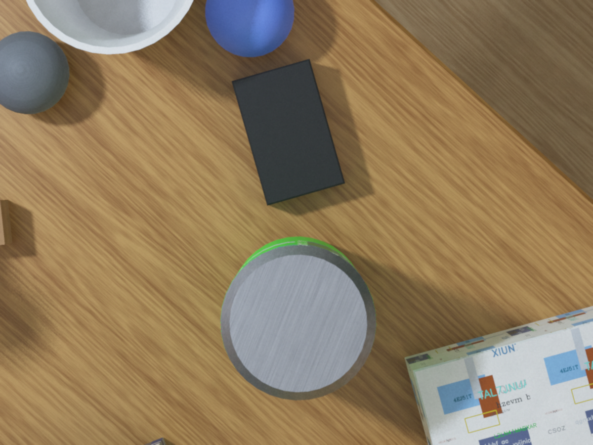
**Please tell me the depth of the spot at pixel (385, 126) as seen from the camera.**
82.1 cm

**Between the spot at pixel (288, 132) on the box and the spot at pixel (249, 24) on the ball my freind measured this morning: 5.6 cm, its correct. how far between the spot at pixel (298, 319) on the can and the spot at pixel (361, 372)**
13 cm

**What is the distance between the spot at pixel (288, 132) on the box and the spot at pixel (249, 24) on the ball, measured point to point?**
5.6 cm

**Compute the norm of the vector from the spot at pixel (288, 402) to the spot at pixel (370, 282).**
7.1 cm

